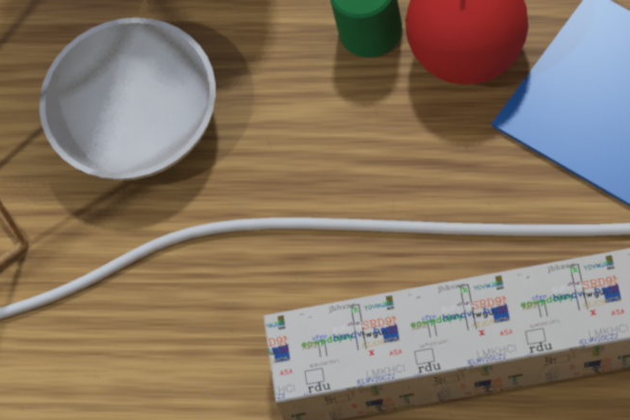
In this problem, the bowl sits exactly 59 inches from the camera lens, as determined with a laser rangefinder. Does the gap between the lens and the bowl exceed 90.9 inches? No
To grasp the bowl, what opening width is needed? 4.7 inches
